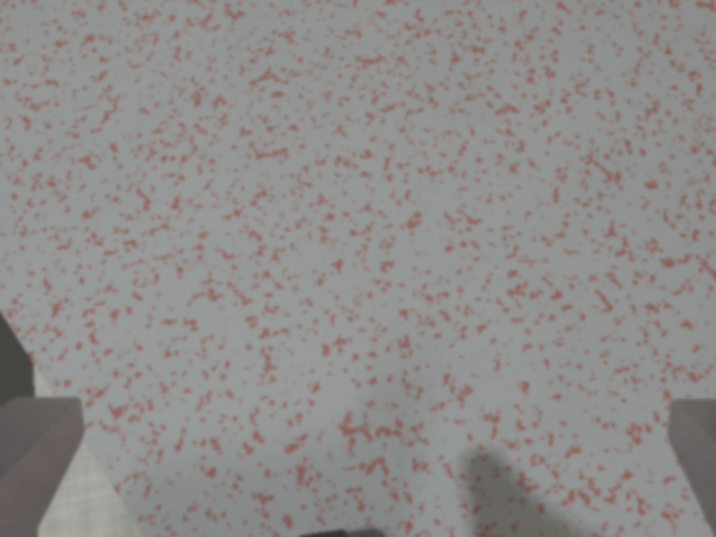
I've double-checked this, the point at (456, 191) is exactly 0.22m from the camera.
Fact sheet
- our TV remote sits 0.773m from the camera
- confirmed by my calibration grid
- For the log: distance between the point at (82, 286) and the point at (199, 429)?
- About 0.05m.
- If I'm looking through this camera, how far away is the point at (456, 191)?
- 0.22m.
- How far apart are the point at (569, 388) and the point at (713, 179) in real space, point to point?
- About 0.068m.
